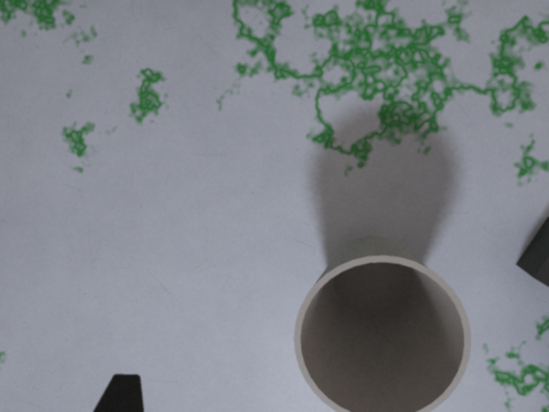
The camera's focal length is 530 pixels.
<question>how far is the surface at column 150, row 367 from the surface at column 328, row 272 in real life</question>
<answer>approx. 193 mm</answer>
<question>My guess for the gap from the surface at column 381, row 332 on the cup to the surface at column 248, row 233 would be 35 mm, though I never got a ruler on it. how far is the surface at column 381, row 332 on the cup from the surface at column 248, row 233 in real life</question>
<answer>approx. 106 mm</answer>
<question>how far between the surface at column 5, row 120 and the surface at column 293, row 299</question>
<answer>approx. 224 mm</answer>
